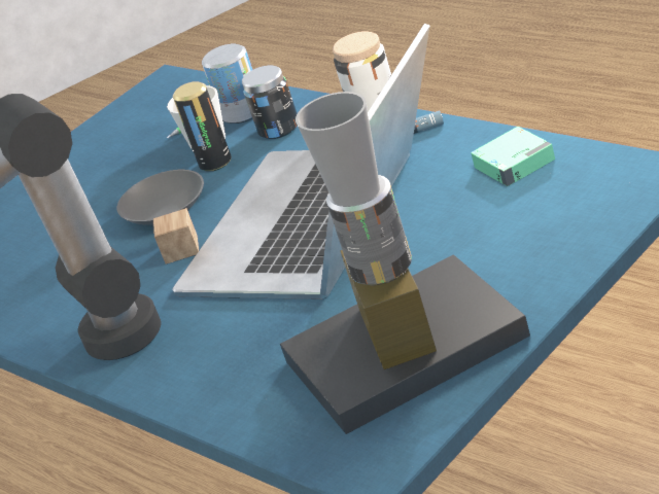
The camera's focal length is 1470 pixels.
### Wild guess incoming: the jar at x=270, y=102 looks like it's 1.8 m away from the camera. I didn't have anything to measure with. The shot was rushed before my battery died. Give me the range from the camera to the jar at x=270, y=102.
2.26 m

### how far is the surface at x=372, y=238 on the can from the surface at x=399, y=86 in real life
0.36 m

